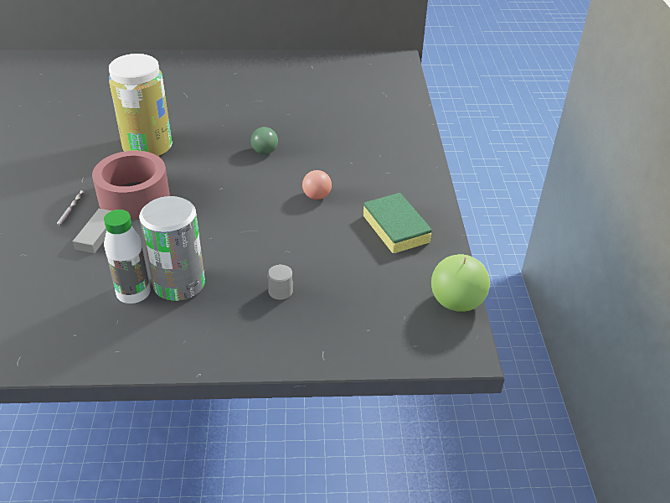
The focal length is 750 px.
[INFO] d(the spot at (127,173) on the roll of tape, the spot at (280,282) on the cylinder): 34.3 cm
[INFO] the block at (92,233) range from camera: 101.4 cm
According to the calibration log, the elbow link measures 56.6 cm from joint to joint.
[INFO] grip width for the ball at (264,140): 4.1 cm
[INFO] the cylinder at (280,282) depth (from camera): 92.8 cm
